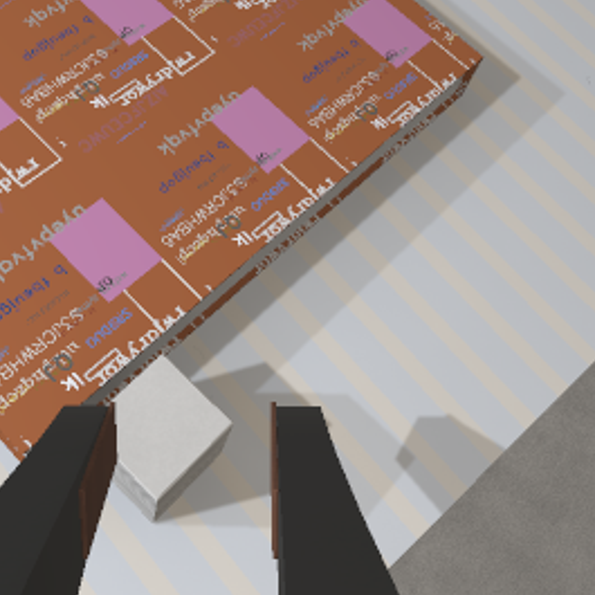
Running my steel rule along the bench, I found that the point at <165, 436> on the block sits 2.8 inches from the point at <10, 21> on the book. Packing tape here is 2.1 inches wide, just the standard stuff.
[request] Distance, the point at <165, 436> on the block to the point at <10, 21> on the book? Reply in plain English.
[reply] It comes to 2.8 inches.
